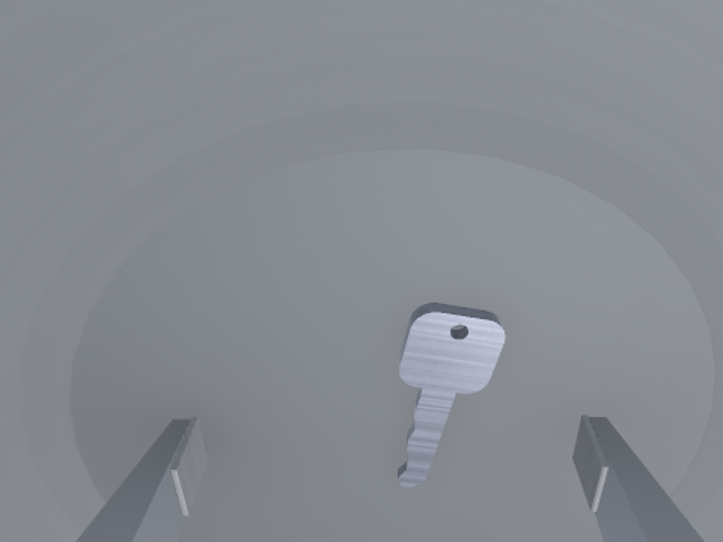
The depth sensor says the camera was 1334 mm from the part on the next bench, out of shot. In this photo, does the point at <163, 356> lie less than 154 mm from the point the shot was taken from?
yes
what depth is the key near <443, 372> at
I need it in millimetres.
129 mm
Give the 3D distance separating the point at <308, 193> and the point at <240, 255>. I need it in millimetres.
19 mm
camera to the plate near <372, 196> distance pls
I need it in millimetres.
112 mm
